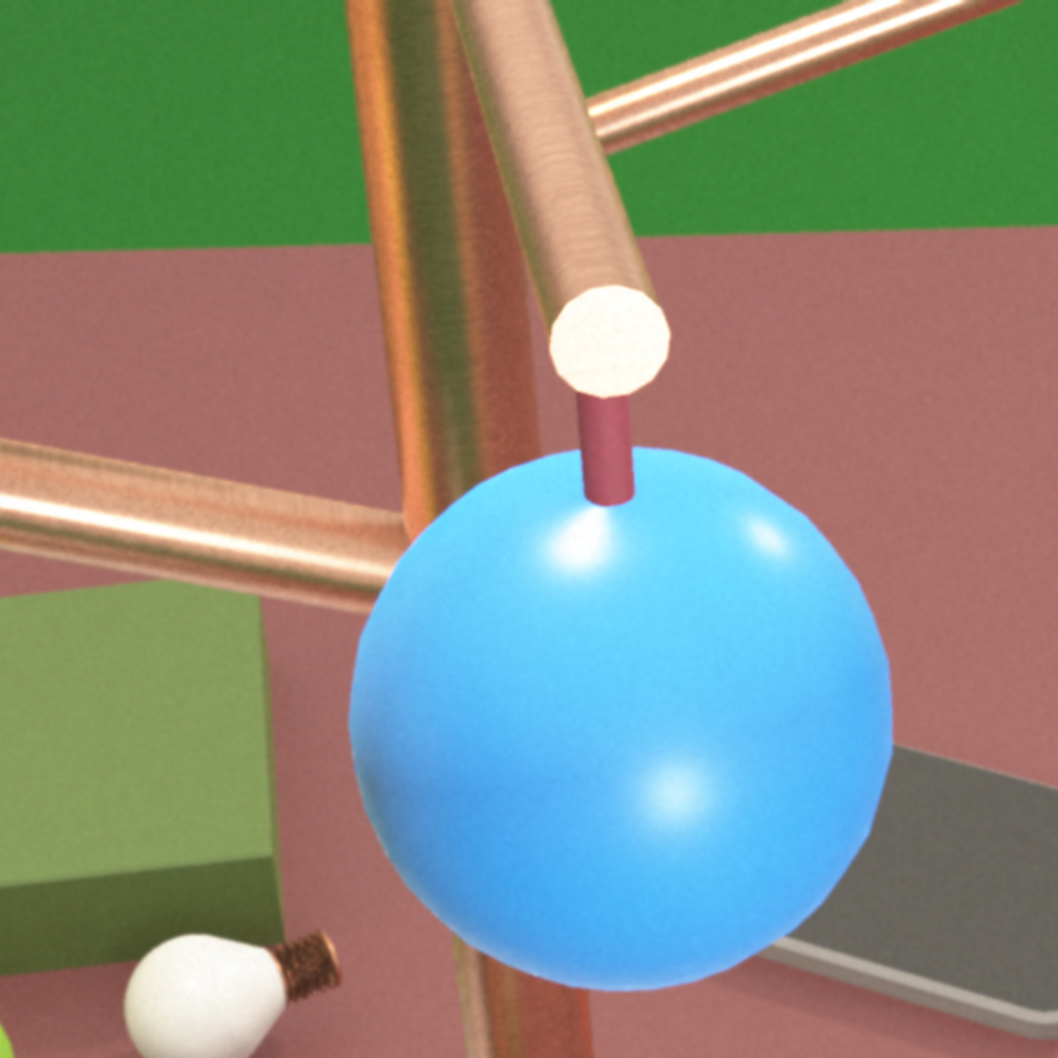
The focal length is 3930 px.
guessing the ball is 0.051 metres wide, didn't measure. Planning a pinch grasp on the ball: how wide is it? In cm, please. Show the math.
Distance from the camera ≈ 28.1 cm
Edges: (349, 718), (891, 718)
Size in pixels = 891 - 349 = 542 px
Actual size = distance from the camera · size in pixels / focal length = 28.1 · 542 / 3930 = 3.9 cm
